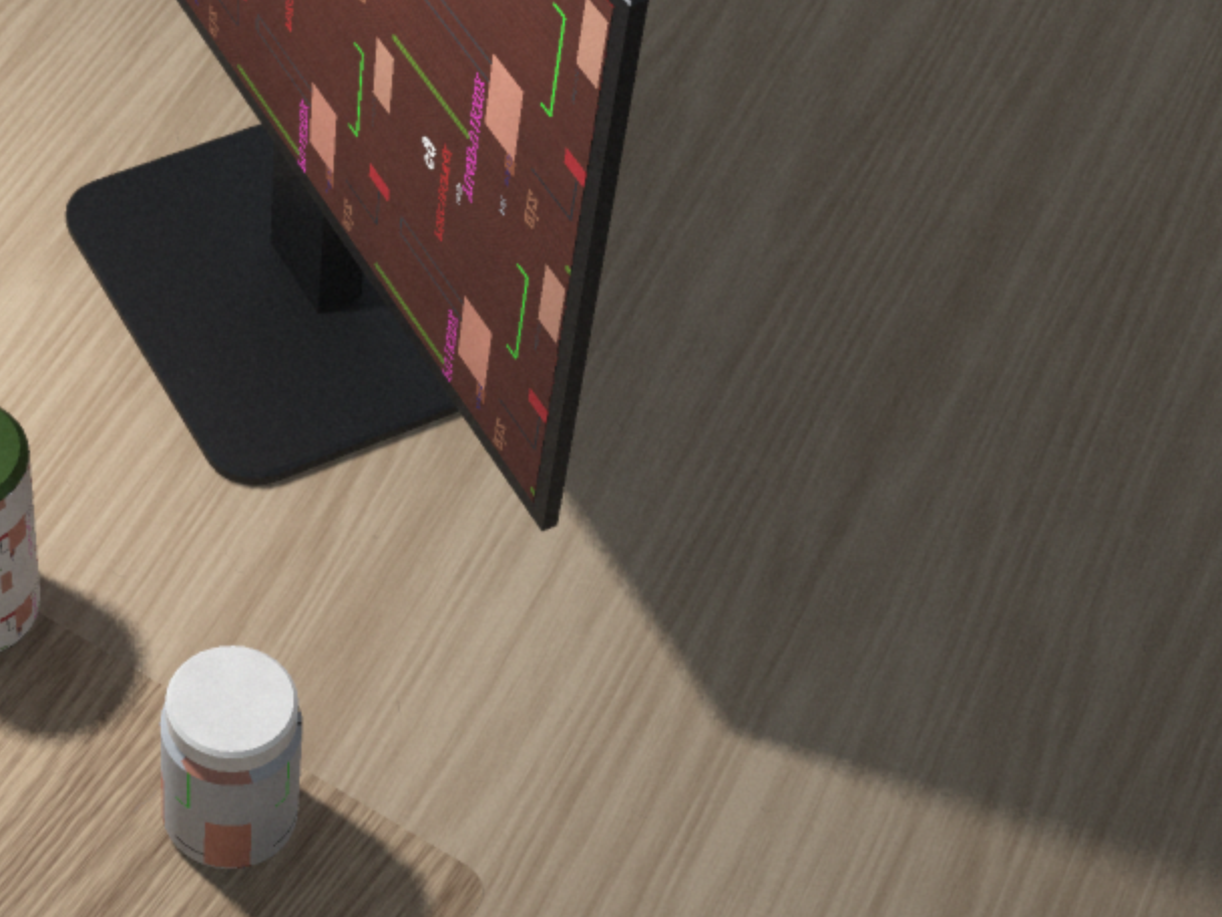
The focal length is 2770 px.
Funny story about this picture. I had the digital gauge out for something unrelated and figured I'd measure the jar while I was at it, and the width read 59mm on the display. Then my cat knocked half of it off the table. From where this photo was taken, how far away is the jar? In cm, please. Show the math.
Real size = 5.9 cm (given)
Endpoints: (161, 757), (300, 757)
Size in the image = 300 − 161 = 139 px
Distance = focal length × real size ÷ size in the image = 2770 × 5.9 ÷ 139 = 117.6 cm
